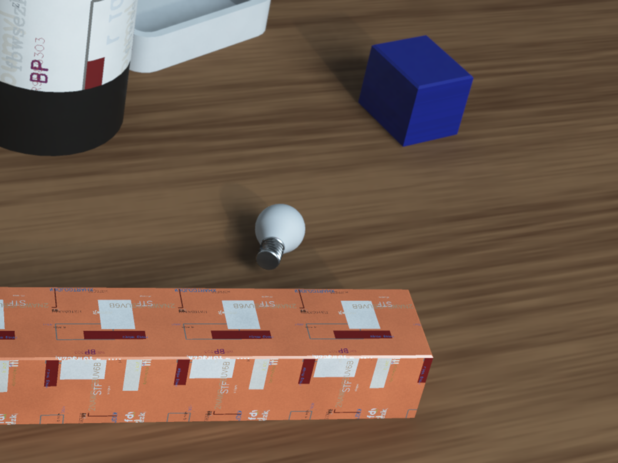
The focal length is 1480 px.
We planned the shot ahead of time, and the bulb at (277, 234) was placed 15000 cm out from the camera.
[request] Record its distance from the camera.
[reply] About 71.4 cm, going by the photo. Is 15000 cm a typo?
